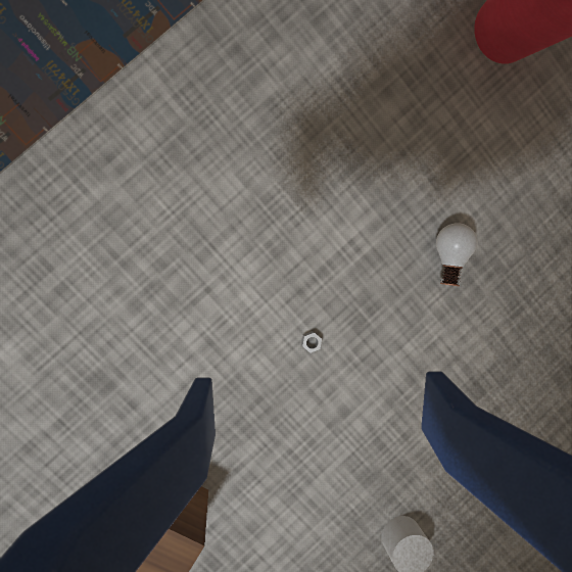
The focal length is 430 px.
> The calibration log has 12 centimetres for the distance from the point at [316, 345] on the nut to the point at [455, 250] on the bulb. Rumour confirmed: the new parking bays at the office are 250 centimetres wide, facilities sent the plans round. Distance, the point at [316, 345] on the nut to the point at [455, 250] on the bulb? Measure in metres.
0.12 meters
